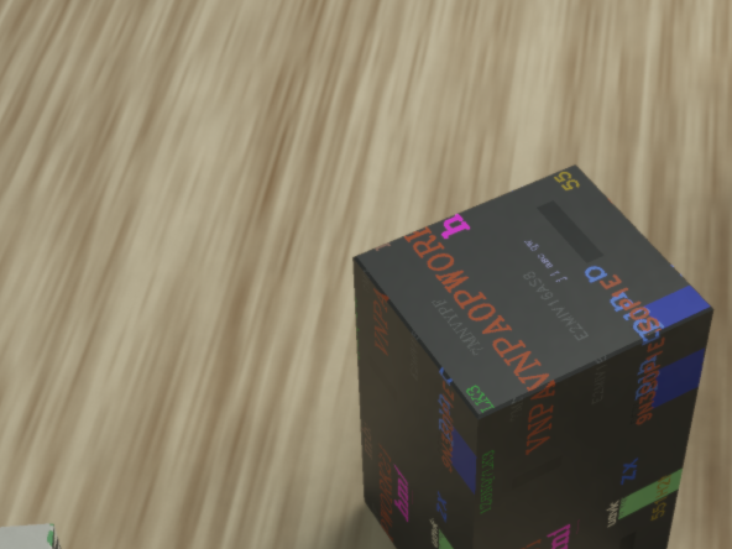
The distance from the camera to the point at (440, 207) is 632 millimeters.
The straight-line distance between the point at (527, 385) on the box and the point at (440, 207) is 222 millimeters.
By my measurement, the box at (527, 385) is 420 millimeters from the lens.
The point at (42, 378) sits 582 millimeters from the camera.
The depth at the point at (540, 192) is 469 millimeters.
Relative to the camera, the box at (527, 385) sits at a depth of 420 millimeters.
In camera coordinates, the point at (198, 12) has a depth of 725 millimeters.
